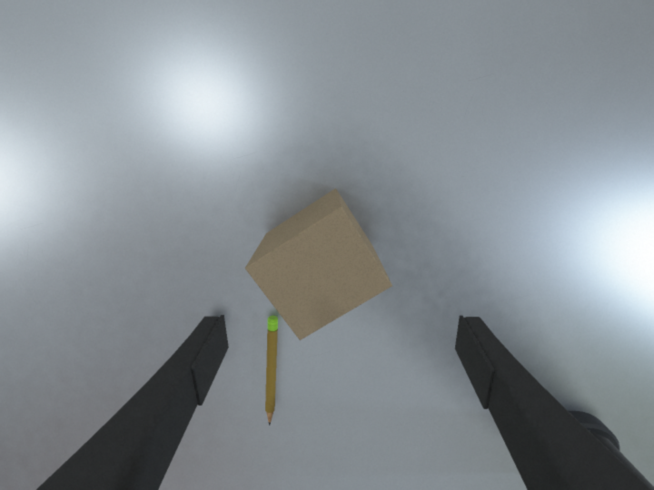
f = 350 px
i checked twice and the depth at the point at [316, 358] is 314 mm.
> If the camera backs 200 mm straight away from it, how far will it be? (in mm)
514 mm
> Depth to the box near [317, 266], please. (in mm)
202 mm
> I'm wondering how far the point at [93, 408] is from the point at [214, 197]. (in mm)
233 mm
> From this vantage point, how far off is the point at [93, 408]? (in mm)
325 mm
